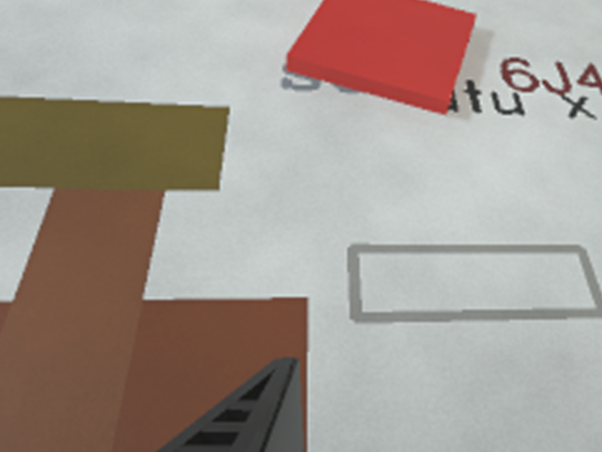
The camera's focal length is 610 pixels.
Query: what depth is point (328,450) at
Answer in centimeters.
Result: 12.5 centimeters
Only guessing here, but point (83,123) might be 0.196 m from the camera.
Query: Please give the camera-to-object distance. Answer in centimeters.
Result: 17.9 centimeters
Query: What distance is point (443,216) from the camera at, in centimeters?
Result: 16.1 centimeters
